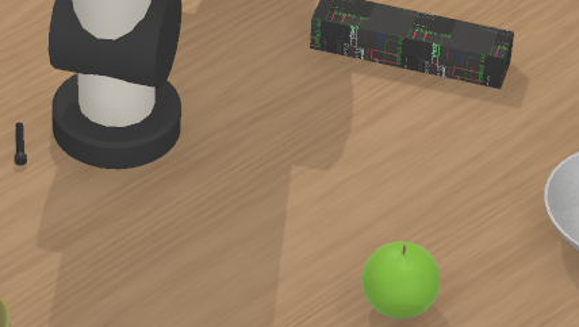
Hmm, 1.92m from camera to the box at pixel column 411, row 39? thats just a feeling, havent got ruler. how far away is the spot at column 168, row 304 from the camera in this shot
About 2.32m.
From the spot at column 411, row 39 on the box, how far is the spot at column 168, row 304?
About 0.42m.
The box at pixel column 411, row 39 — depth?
About 2.56m.
